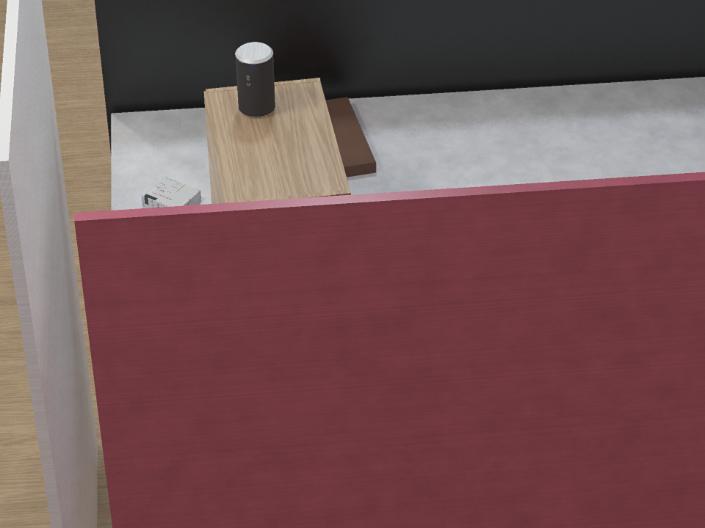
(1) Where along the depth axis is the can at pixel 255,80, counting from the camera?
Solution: Close to 11.4 feet.
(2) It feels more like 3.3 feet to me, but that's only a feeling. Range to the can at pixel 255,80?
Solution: Its depth is about 11.4 feet.
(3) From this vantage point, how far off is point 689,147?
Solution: It's 12.9 feet away.
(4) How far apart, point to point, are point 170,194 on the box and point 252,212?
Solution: Roughly 2.8 feet.
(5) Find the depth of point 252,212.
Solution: 9.7 feet.
